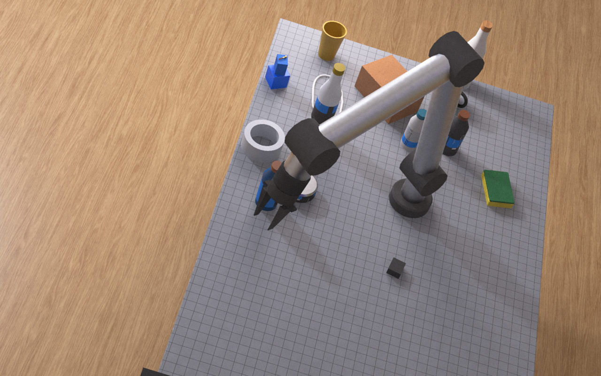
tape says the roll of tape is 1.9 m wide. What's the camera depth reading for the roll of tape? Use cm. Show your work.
1.9 m can't be right, so I'll go by the picture.
Real span ≈ 10.4 cm
Endpoints: (243, 134), (281, 147)
Apparent span = sqrt((281 - 243)^2 + (147 - 134)^2) = 40 px
Focal length ≈ 1090 px
Distance = focal length * real span / apparent span = 1090 * 10.4 / 40 = 283.4 cm
